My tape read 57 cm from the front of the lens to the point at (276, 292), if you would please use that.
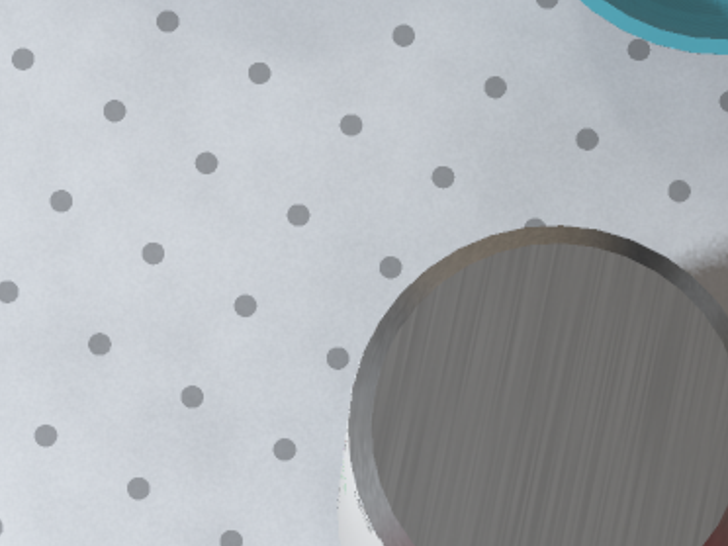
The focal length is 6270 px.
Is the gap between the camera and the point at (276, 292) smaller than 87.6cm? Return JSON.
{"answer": true}
